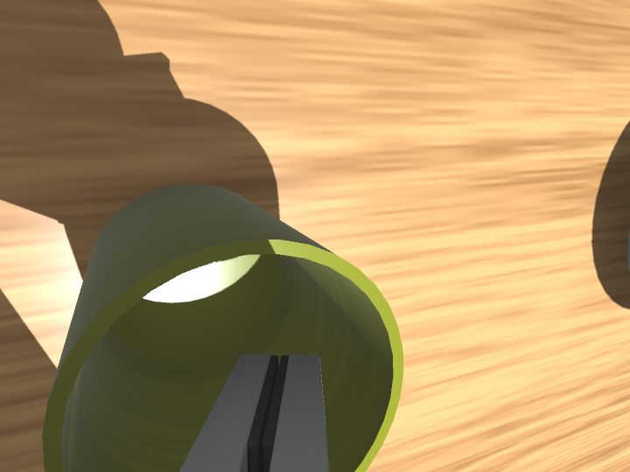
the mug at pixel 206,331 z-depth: 17.5 cm
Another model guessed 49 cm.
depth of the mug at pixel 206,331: 17.5 cm
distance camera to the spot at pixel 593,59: 23.1 cm
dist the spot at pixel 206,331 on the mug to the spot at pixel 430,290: 11.7 cm
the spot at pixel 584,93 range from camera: 23.4 cm
